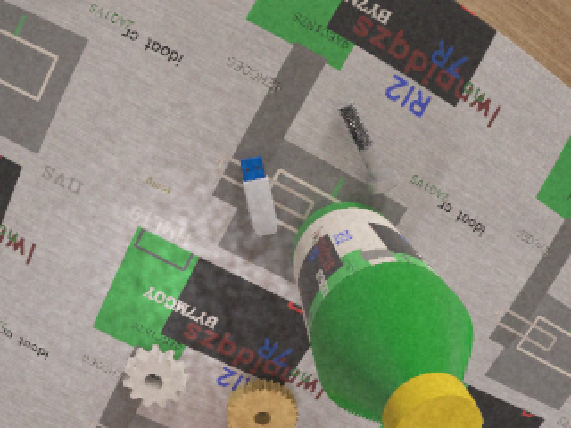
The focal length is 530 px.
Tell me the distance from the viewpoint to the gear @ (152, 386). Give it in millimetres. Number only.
319
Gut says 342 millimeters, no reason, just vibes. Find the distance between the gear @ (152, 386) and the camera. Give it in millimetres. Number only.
319
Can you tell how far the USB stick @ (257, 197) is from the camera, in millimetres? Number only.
291
